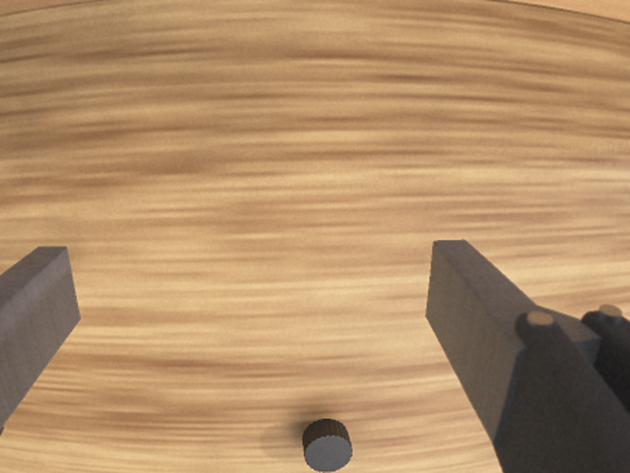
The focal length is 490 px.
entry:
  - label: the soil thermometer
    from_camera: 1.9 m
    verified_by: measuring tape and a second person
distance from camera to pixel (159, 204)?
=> 0.196 m
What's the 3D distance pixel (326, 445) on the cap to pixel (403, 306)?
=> 0.074 m
